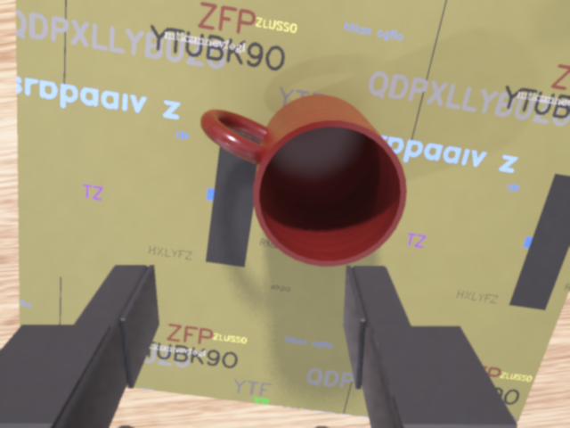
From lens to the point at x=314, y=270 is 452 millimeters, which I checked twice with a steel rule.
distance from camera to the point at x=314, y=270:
452 millimeters.
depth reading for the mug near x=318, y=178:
419 millimeters.
